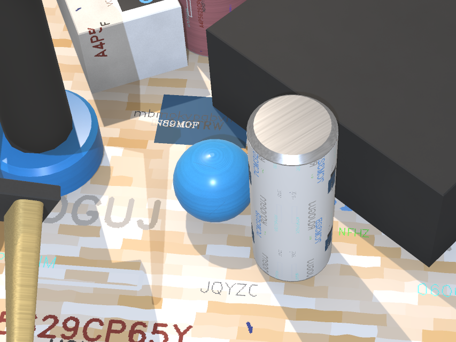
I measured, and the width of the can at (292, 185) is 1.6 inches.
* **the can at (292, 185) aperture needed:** 1.6 inches
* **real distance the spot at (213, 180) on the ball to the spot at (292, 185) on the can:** 2.9 inches
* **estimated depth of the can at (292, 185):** 18.6 inches
